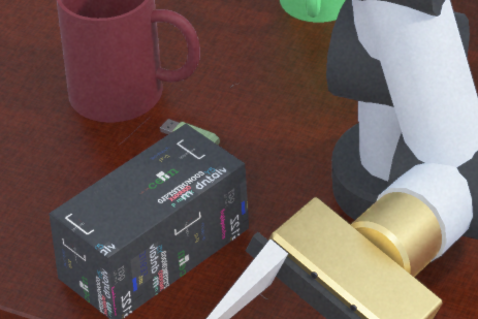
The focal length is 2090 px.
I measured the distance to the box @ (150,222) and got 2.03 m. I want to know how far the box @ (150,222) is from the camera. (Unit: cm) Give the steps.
Distance = 203.0 cm (from the question)
Answer: 203.0 cm
